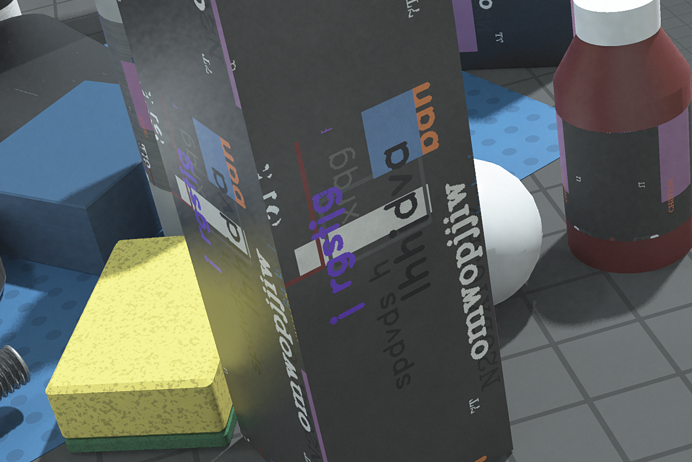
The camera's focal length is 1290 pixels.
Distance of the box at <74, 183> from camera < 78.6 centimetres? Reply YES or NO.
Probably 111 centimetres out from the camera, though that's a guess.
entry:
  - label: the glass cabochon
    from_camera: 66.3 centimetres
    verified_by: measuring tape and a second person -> YES
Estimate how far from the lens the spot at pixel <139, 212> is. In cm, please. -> Around 56.2 centimetres.
